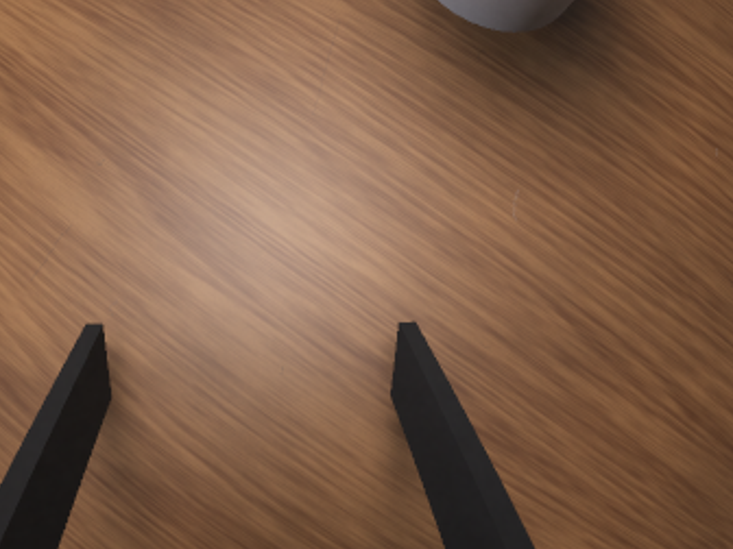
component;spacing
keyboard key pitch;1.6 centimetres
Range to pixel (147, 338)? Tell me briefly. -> About 14.8 centimetres.
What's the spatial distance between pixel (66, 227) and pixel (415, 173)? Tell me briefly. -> Approximately 9.9 centimetres.
